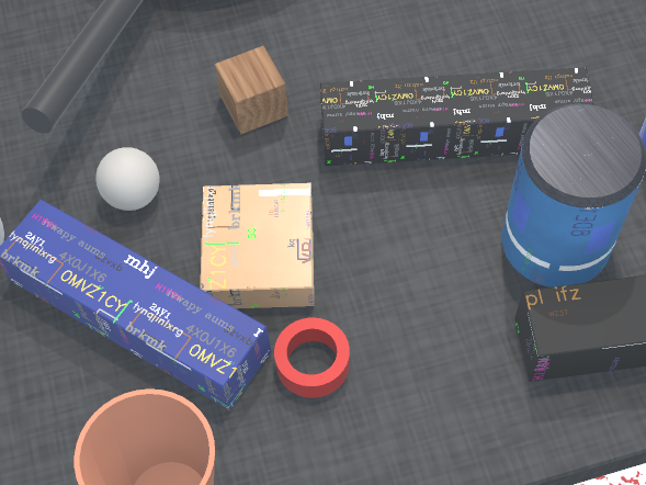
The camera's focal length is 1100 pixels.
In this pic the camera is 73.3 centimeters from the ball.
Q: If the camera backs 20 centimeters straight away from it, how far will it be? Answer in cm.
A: 93.3 centimeters
